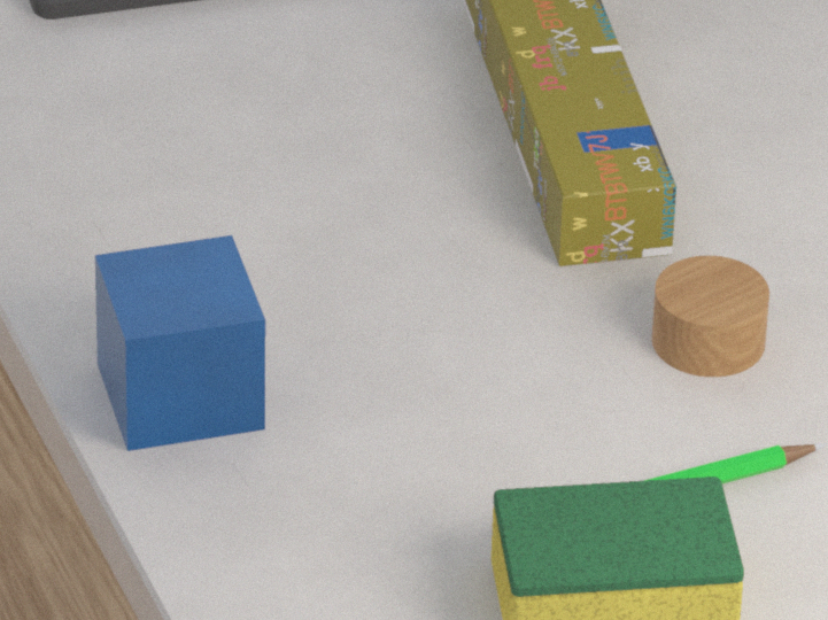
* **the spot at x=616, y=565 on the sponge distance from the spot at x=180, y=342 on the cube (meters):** 0.21
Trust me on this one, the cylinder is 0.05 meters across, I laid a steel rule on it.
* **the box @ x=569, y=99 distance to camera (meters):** 2.28
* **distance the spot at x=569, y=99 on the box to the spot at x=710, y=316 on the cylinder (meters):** 0.16
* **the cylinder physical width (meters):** 0.05
